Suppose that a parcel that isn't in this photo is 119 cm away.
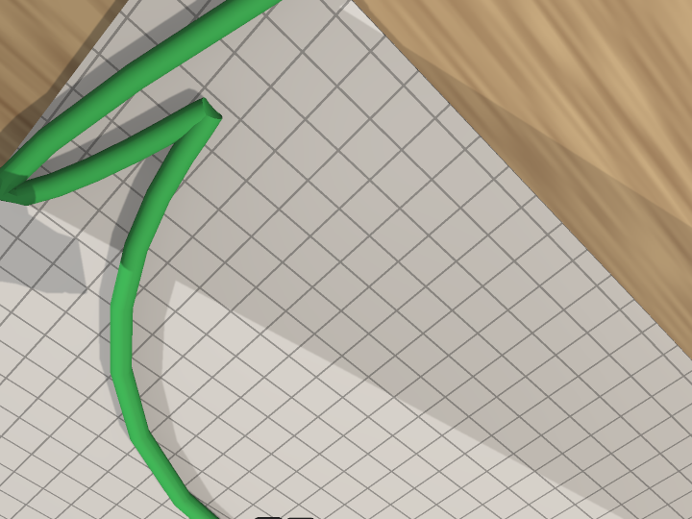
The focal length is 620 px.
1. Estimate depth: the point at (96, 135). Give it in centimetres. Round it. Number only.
17
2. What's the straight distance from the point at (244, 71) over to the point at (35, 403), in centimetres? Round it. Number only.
13
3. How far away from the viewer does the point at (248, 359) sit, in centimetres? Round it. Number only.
20
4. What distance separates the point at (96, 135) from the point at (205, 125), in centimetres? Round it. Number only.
3
